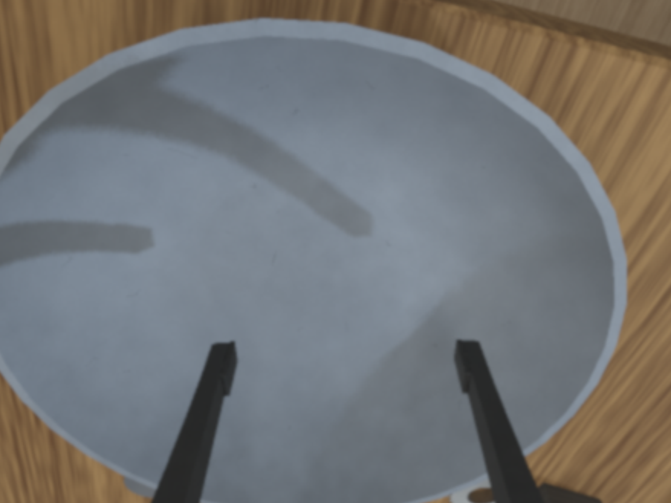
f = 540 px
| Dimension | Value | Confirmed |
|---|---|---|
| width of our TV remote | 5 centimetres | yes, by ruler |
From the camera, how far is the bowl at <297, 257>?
17.8 centimetres

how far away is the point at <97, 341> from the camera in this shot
17.6 centimetres

